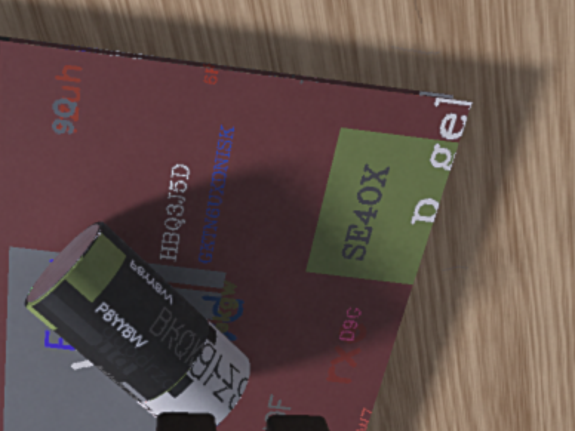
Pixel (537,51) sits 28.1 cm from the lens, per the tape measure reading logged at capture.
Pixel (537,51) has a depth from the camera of 28.1 cm.
